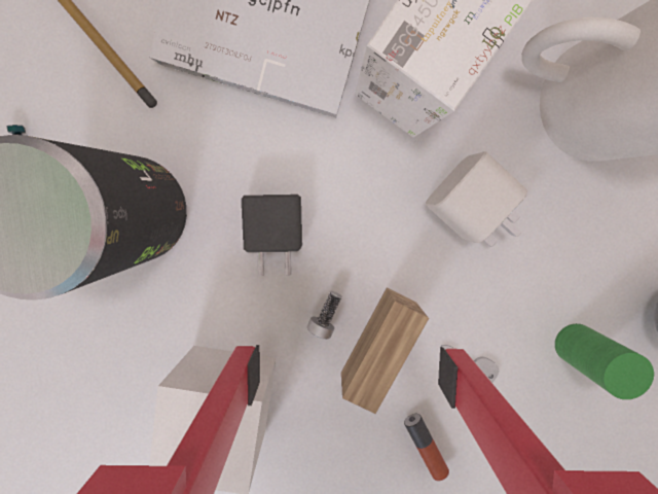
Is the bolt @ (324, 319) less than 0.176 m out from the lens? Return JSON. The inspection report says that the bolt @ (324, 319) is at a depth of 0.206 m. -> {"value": false}
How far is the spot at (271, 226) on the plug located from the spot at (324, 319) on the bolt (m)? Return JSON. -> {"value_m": 0.056}
